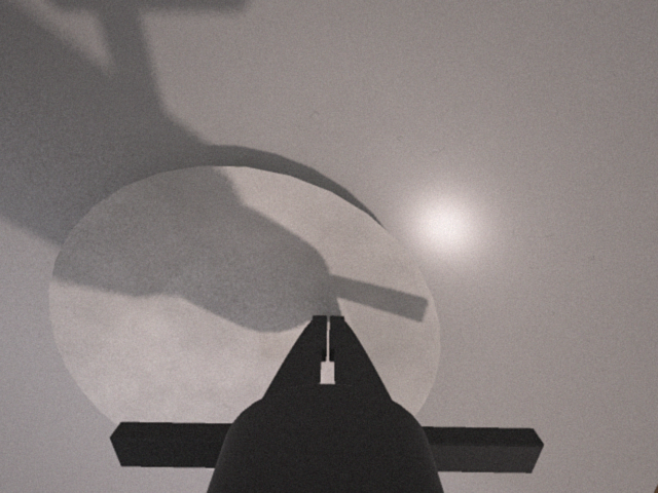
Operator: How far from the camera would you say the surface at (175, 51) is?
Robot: 0.113 meters
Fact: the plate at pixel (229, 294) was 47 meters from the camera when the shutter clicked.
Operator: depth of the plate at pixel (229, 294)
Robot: 47 meters can't be right. It looks like about 0.152 meters.
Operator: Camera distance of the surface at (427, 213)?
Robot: 0.136 meters
